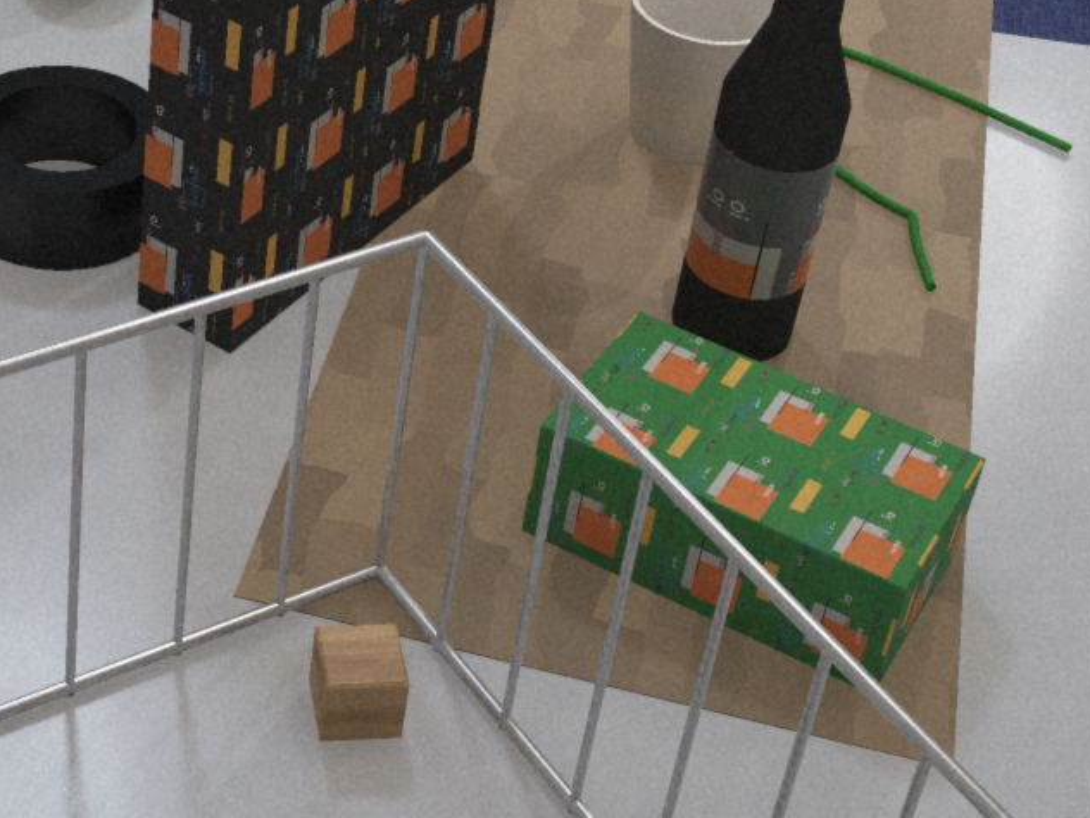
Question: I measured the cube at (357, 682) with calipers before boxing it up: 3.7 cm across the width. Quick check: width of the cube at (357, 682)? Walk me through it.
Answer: Actual span = 3.7 cm (from the question)
So the width is 3.7 cm.
